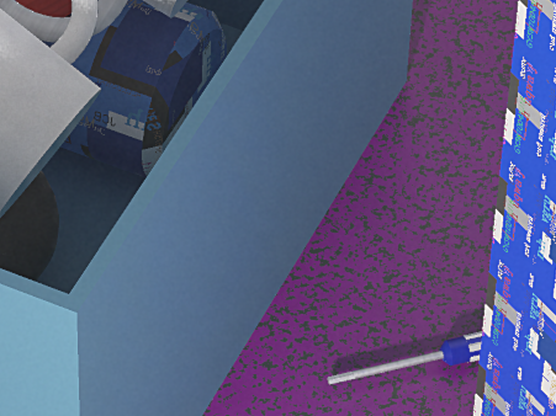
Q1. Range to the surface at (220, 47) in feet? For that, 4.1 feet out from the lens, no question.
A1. That's 4.1 feet.

